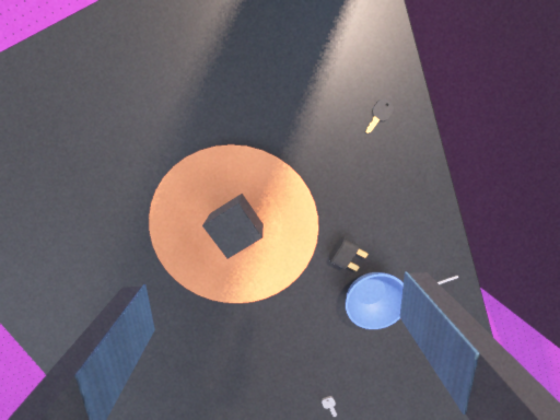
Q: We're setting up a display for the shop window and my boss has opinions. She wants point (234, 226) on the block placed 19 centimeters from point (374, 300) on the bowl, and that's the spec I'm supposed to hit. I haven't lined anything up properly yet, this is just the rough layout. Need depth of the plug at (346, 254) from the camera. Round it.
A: 38 centimeters.
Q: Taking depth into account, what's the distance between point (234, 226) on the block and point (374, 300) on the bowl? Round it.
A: I get 24 centimeters.
